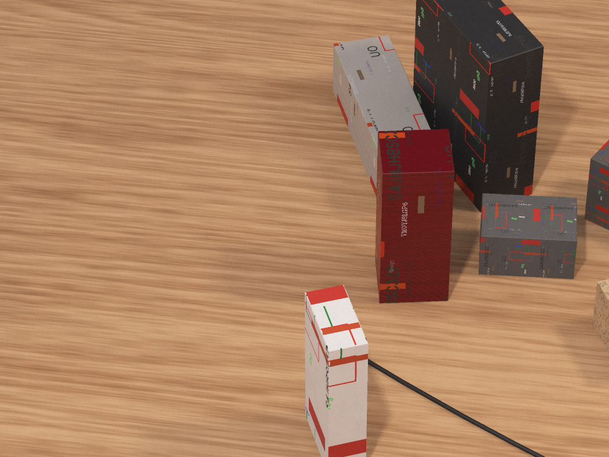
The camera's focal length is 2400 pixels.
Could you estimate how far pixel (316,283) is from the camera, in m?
The z-distance from the camera to pixel (316,283) is 2.54 meters.
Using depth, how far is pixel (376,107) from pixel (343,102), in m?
Between pixel (376,107) and pixel (343,102), the distance is 0.09 meters.
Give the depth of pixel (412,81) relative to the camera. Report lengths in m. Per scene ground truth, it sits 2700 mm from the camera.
The z-distance from the camera to pixel (412,81) is 2.7 meters.
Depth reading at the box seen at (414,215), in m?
Relative to the camera, the box seen at (414,215) sits at a depth of 2.36 meters.
